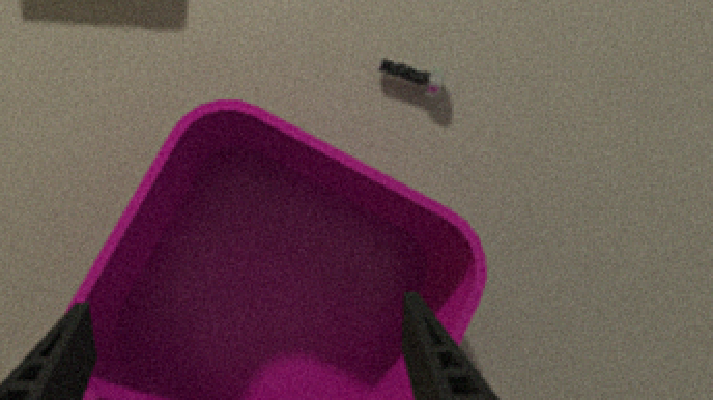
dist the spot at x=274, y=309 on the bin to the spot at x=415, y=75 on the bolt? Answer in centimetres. 9.4
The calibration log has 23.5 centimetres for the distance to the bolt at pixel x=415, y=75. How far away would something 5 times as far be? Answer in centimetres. 117.5
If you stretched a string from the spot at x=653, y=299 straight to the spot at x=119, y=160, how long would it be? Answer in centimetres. 19.2
